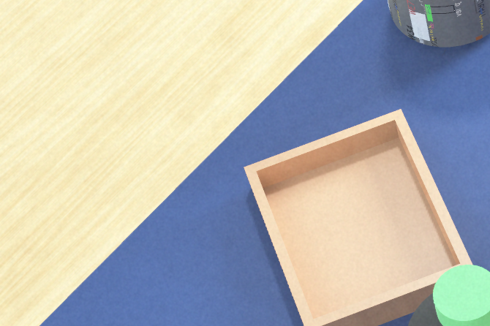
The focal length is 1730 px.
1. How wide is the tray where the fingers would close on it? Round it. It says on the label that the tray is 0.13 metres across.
0.13 metres.
